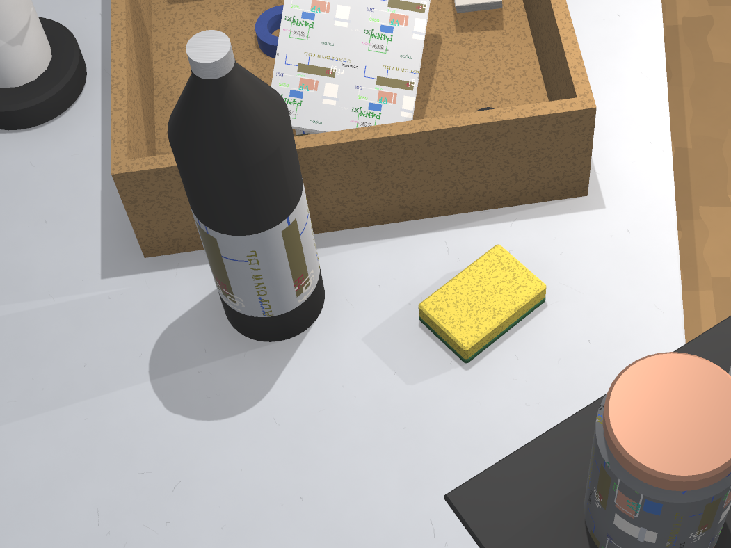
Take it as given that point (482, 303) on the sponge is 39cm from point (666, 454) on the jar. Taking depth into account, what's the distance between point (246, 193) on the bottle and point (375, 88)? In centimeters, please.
21.5
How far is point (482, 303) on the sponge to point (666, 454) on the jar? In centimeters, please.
39
